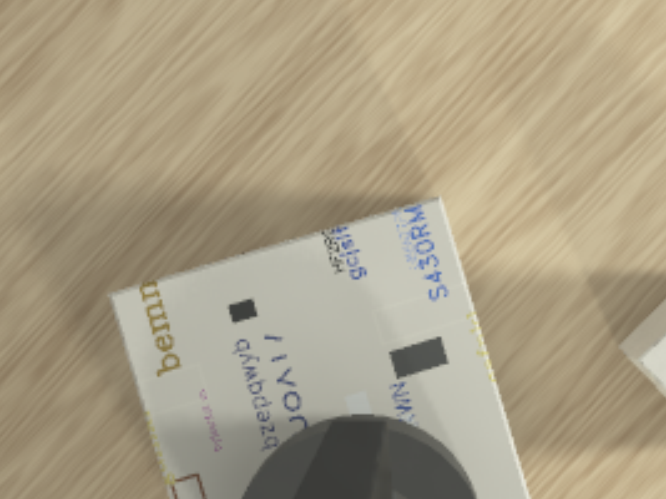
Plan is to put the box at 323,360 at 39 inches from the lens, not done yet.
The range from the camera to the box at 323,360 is 13.9 inches.
